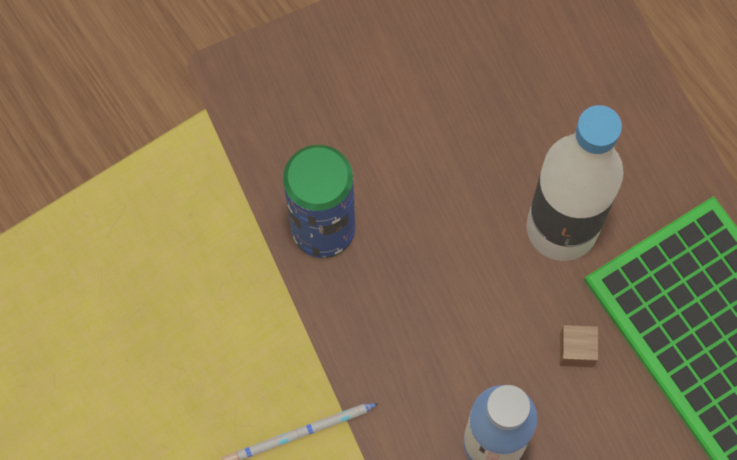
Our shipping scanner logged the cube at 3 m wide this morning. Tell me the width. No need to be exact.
About 3 cm, going by the photo. Is 3 m a typo?
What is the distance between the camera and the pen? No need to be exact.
125 cm
